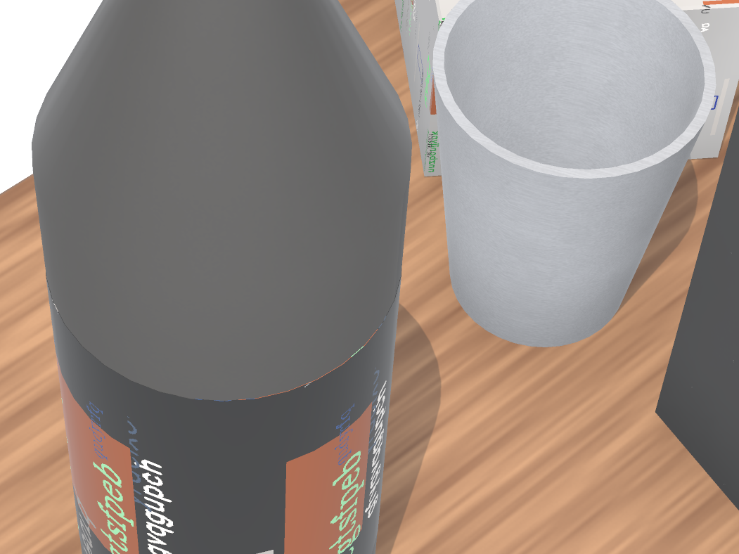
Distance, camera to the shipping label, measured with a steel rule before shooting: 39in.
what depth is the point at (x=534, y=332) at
25in
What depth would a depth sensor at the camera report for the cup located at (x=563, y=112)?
25.2in
